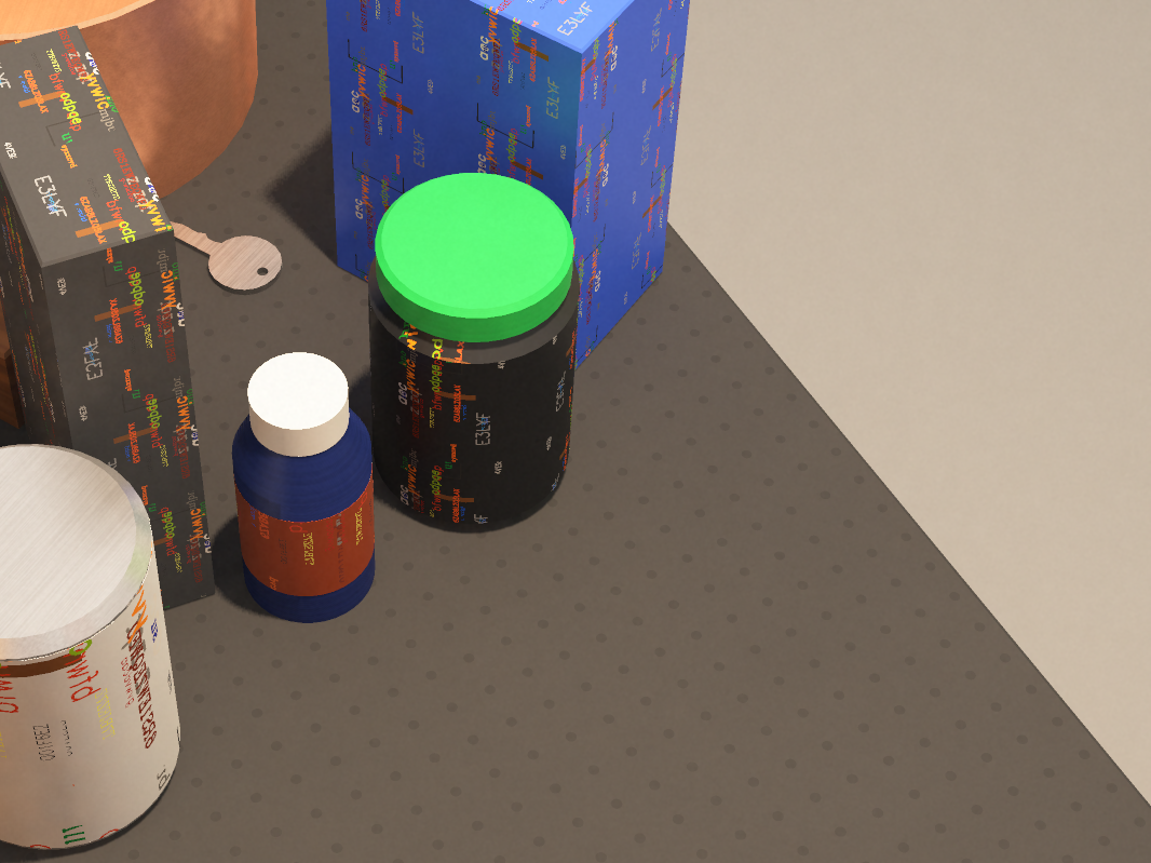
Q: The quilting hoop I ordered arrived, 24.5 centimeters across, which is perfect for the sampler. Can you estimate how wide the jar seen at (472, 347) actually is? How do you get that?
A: Depth: about 79.8 cm
Endpoints: (369, 348), (574, 348)
Span in pixels = 574 - 369 = 205 px
Focal length: about 2550 px
True span = depth * span in pixels / focal length = 79.8 * 205 / 2550 = 6.4 cm
